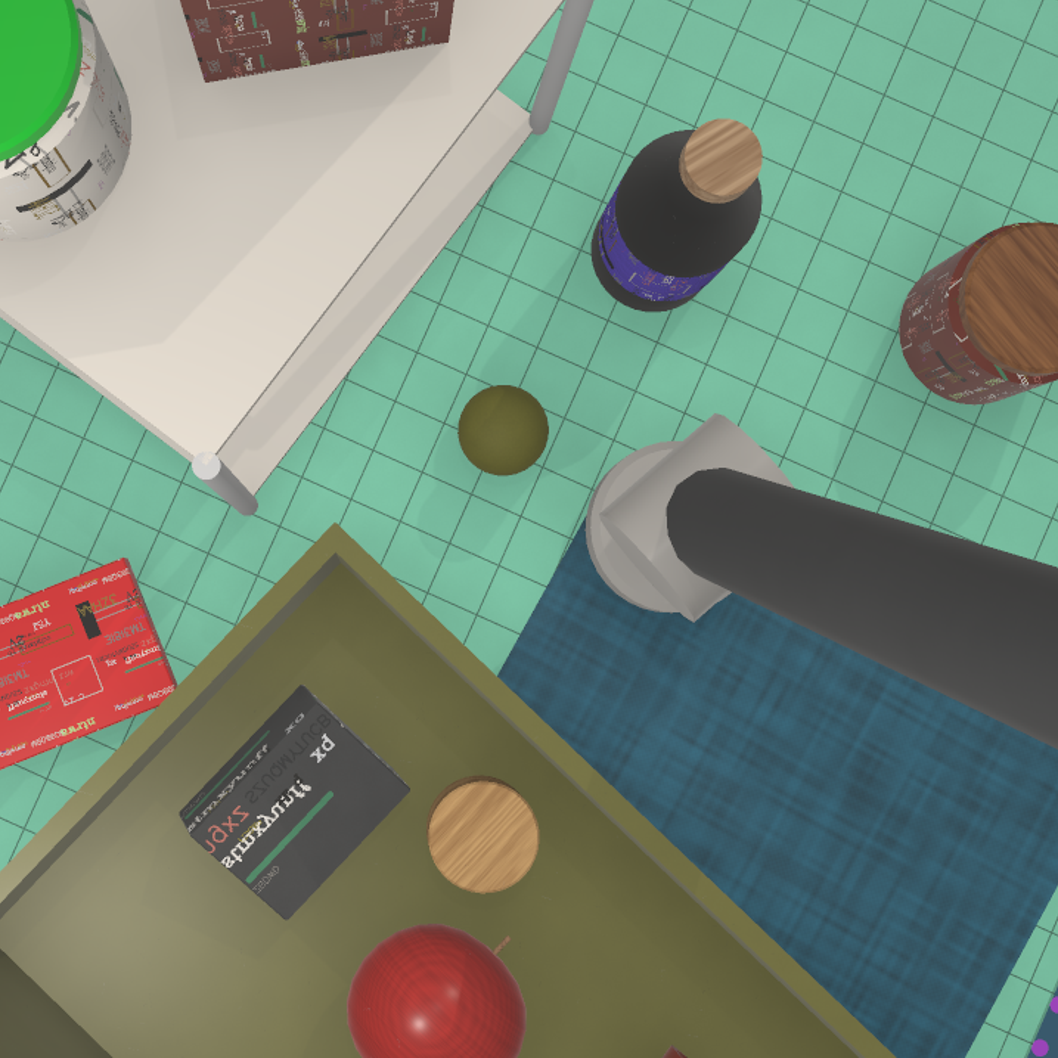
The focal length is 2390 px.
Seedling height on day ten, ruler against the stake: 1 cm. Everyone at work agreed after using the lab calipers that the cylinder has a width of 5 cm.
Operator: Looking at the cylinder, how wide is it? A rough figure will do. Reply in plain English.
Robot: The physical width of the cylinder comes out to 5 cm.
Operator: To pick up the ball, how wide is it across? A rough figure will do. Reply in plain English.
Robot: The physical width of the ball comes out to 4 cm.
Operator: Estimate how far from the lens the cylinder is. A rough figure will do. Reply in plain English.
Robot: In camera coordinates, the cylinder has a depth of 103 cm.
